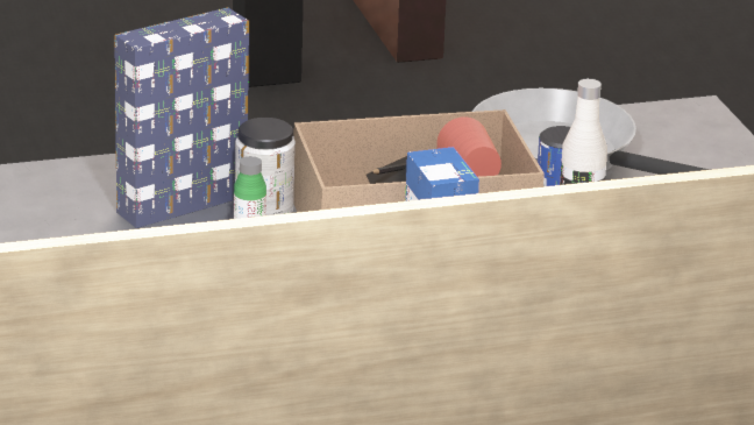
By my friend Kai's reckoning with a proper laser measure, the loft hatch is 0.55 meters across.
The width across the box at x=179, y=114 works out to 0.19 meters.
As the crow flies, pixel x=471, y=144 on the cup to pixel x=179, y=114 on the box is 0.4 meters.
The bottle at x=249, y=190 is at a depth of 3.45 meters.
